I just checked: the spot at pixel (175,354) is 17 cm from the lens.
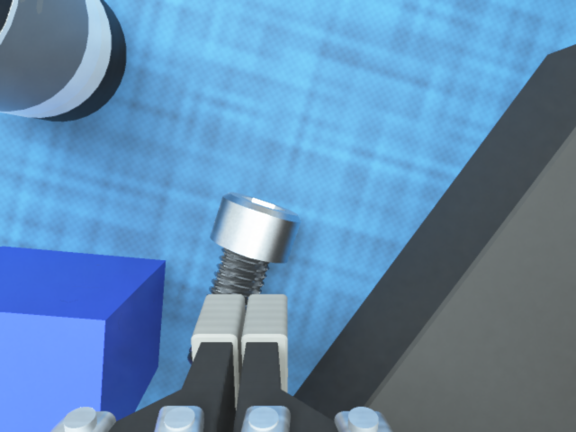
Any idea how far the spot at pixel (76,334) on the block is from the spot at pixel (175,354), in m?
0.071 meters
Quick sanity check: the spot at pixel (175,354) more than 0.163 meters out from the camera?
yes
